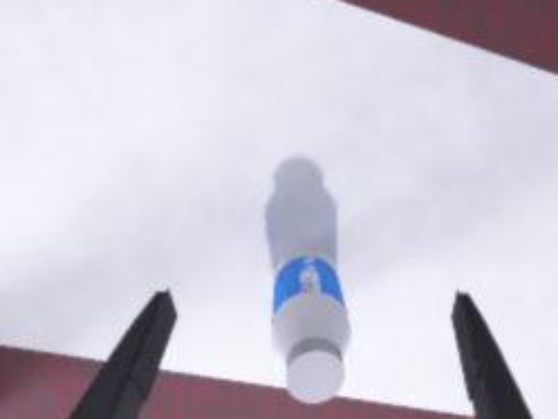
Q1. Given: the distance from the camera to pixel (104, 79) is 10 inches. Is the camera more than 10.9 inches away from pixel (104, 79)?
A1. no

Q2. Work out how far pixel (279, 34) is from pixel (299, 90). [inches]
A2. 1.2

